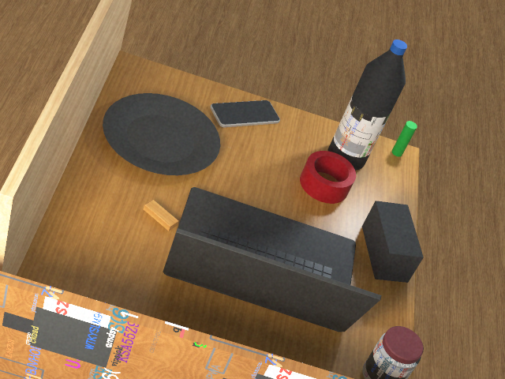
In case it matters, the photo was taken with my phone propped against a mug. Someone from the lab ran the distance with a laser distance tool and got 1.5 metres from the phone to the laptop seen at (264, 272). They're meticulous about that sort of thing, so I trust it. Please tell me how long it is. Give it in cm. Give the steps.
Distance from the camera = 150.0 cm, as given
Edges: (176, 229), (380, 297)
Apparent span = √((380 - 176)² + (297 - 229)²) = 215 px
Focal length ≈ 940 px
Real span = distance from the camera × apparent span / focal length = 150.0 × 215 / 940 = 34.3 cm
